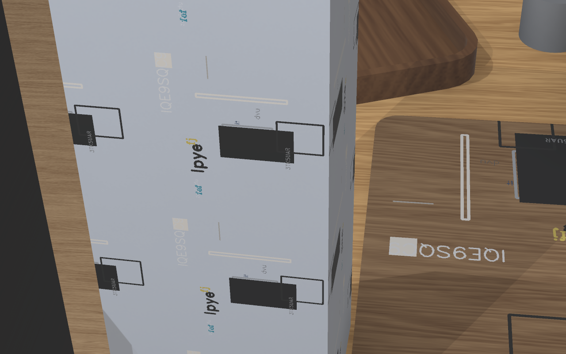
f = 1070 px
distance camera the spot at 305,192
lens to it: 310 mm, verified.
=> The stated value is 310 mm.
